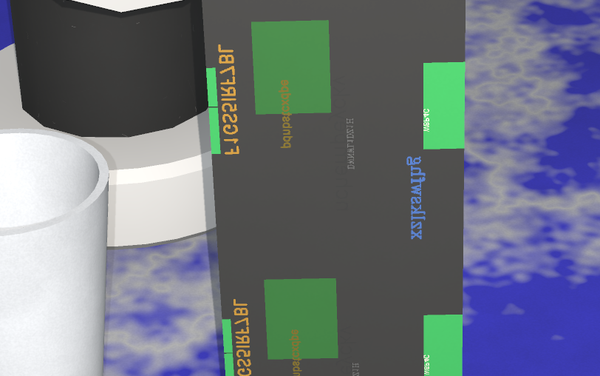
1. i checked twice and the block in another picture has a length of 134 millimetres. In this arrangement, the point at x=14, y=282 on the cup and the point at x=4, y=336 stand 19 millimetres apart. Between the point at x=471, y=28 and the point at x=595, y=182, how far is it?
~126 millimetres
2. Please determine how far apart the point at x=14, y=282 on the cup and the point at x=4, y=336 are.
19 millimetres
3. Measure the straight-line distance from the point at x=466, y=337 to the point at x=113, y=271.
~120 millimetres
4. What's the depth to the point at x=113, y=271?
~671 millimetres
